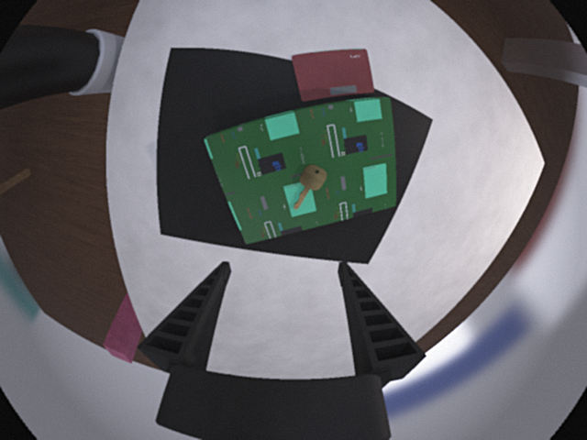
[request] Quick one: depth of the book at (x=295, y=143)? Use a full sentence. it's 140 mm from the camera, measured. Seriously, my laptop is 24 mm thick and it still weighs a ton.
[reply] Relative to the camera, the book at (x=295, y=143) sits at a depth of 140 mm.
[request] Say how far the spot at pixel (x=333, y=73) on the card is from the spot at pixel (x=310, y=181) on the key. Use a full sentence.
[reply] The vector from the spot at pixel (x=333, y=73) on the card to the spot at pixel (x=310, y=181) on the key has a length of 91 mm.
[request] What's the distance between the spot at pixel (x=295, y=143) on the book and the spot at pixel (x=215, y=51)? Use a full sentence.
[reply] Measured in 3D, the distance from the spot at pixel (x=295, y=143) on the book to the spot at pixel (x=215, y=51) is 101 mm.
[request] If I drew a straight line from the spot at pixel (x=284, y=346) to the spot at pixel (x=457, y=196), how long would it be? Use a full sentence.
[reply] In the real scene, the spot at pixel (x=284, y=346) and the spot at pixel (x=457, y=196) are separated by 372 mm, point to point.
